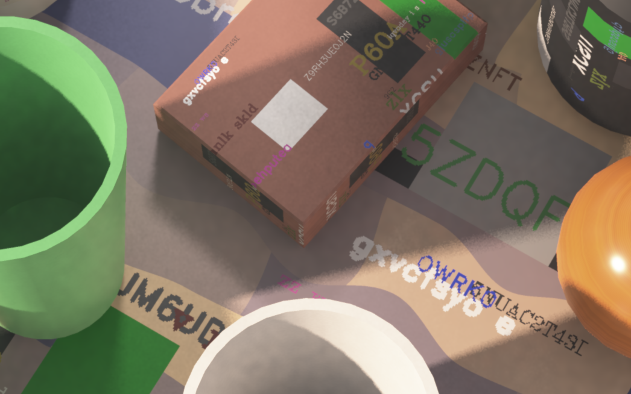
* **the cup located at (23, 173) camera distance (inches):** 26
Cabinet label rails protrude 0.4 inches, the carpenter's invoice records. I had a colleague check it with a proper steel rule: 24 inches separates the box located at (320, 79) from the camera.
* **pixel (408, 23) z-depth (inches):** 24
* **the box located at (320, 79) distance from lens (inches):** 24
